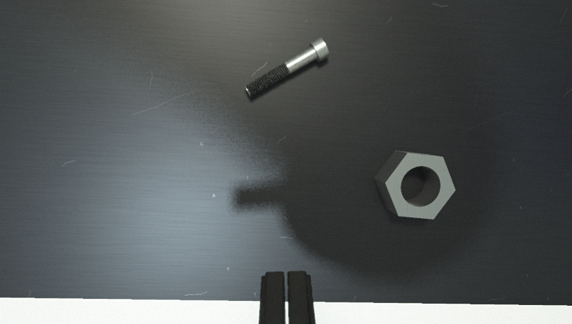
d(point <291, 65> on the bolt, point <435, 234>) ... 14.7 cm
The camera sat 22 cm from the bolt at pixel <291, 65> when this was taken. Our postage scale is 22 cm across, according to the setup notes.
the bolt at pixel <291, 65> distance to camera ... 22 cm
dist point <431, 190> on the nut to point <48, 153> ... 23.8 cm
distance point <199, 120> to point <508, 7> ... 21.1 cm
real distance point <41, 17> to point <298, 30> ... 15.1 cm
